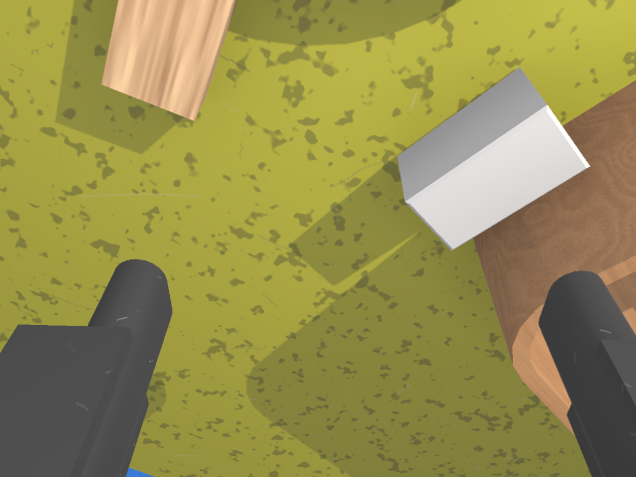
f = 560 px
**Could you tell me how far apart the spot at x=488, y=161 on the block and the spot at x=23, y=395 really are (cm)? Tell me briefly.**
I'd say 16 centimeters.

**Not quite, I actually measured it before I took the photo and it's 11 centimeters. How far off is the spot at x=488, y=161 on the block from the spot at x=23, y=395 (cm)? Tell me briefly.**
Straight line: 11 centimeters.

